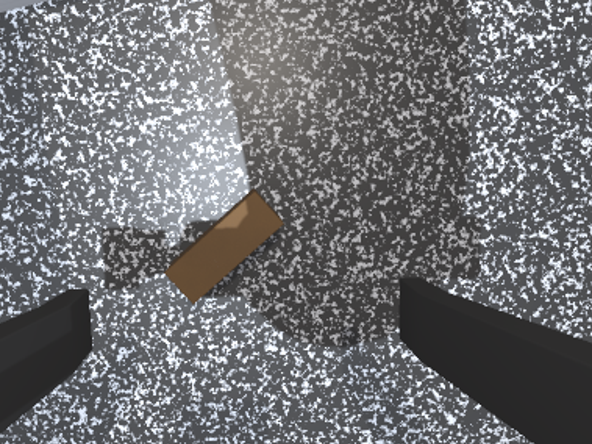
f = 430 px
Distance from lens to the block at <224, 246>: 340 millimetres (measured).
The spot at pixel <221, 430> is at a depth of 413 millimetres.
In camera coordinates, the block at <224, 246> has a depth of 340 millimetres.
